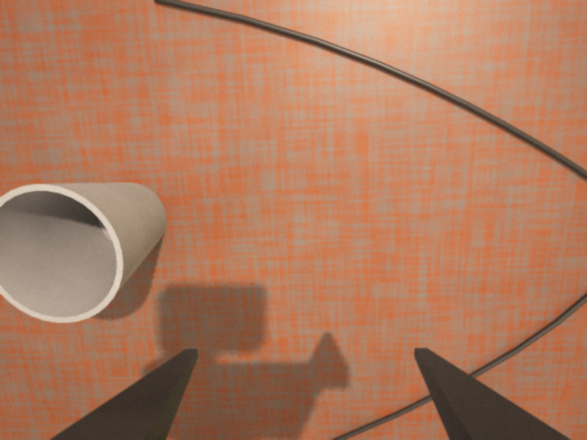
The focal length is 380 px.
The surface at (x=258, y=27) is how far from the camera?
9.4 inches
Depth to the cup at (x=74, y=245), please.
9.5 inches
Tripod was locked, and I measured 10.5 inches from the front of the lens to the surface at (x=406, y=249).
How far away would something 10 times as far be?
105 inches
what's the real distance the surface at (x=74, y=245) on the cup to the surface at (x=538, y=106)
12.1 inches
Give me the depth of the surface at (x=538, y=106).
9.5 inches
